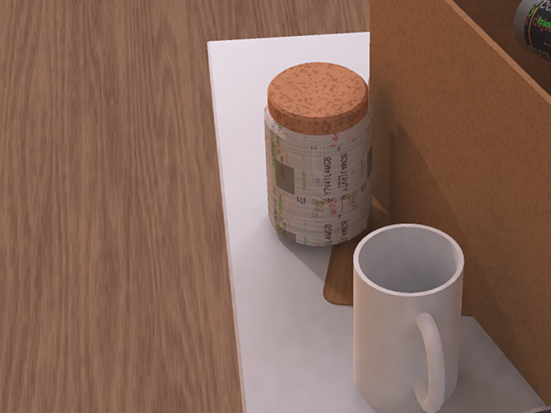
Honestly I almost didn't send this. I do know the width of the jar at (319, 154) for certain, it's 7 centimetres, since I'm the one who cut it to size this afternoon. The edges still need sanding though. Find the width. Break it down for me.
Physical size ~ 7.0 cm, as given
So the width is 7.0 cm.
